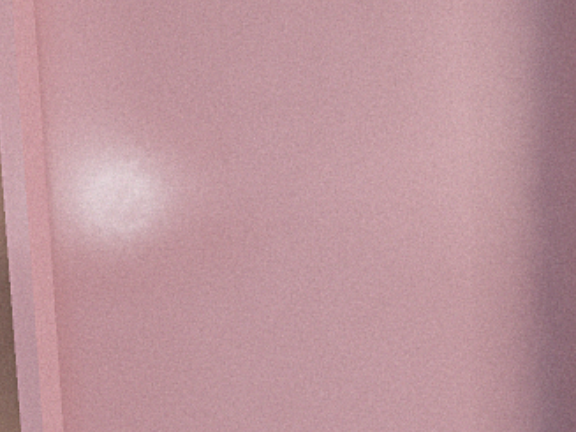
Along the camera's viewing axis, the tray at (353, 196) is 22.5 cm out.
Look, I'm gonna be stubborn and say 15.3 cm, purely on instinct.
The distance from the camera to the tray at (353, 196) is 22.5 cm.
